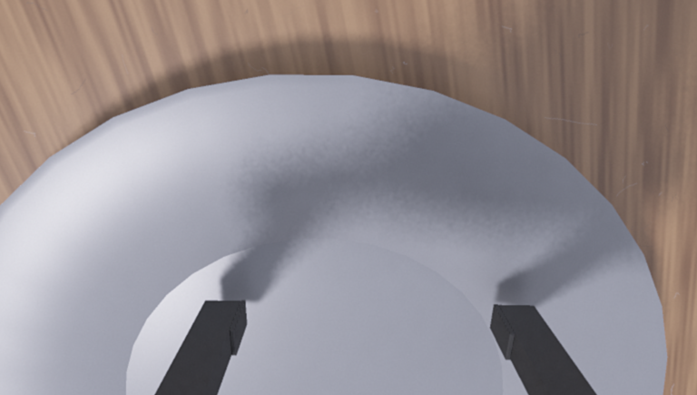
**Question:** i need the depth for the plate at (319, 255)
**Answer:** 15.6 centimetres

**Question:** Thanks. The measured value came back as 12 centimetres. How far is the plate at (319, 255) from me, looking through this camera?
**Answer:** 12 centimetres

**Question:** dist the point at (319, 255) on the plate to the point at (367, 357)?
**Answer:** 3.8 centimetres

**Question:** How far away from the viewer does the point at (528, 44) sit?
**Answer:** 10.7 centimetres

